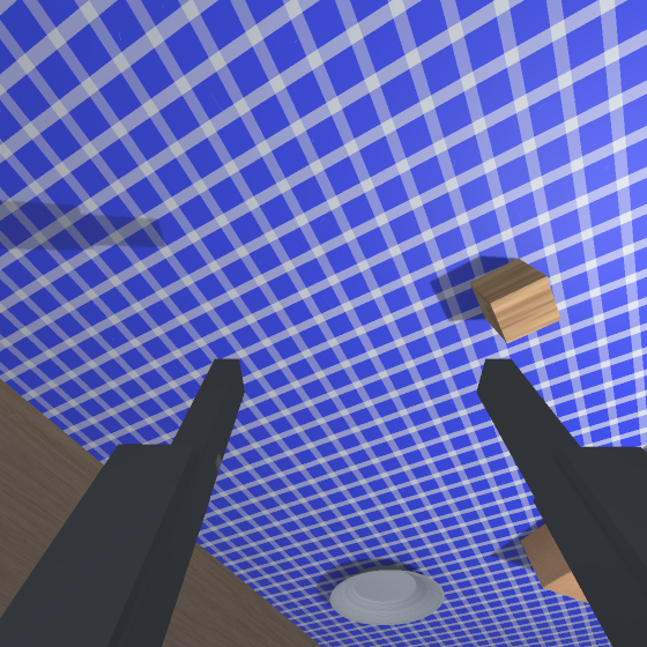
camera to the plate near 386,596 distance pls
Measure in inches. 19.6
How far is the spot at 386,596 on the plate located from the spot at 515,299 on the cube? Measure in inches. 19.7
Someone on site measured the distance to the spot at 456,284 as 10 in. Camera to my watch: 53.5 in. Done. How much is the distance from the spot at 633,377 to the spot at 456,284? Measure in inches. 7.4
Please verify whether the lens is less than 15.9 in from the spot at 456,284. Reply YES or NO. YES
